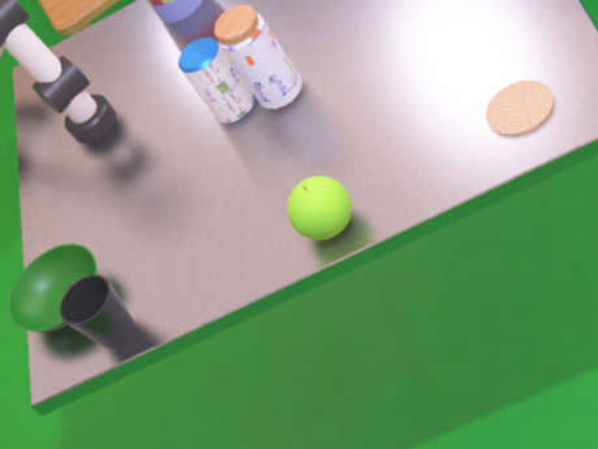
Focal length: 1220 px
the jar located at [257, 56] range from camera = 1.7 m
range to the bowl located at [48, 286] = 1.76 m
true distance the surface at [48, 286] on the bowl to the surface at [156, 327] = 0.22 m
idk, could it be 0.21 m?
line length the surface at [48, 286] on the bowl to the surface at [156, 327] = 0.22 m
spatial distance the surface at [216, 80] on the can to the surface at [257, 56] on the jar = 0.08 m
